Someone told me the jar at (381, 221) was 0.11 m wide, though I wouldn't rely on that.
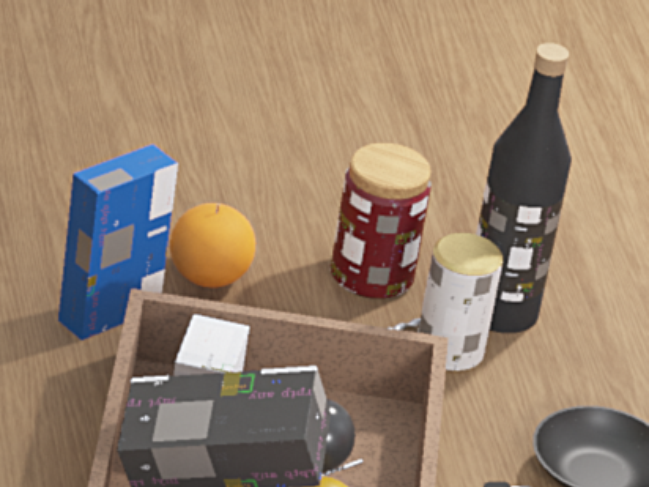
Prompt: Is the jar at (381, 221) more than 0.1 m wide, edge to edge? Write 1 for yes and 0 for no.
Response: 0

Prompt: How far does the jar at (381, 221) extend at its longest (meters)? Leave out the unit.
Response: 0.15

